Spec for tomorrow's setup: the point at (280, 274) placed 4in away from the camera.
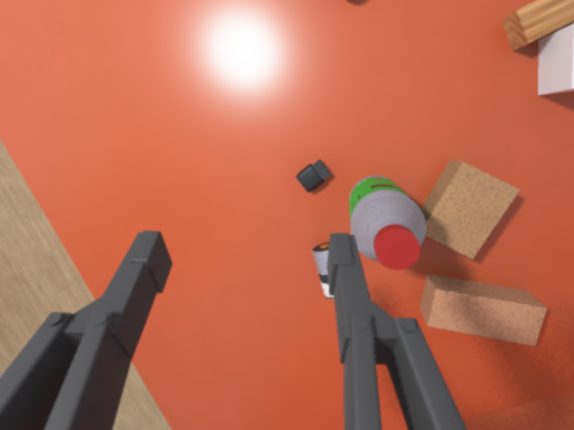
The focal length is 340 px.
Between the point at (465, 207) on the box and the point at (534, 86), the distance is 6in.
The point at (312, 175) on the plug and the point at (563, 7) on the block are 11in apart.
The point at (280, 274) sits 17in from the camera.
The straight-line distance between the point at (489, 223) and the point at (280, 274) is 10in.
